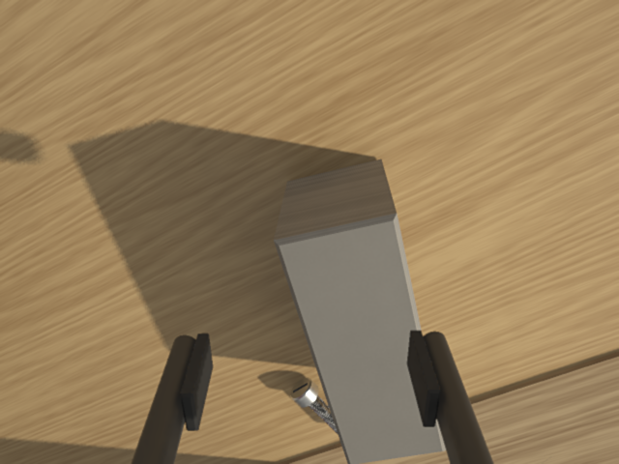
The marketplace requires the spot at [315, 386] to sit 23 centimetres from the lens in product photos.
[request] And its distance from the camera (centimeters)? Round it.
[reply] approx. 21 centimetres
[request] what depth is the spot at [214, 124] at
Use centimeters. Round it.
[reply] approx. 17 centimetres
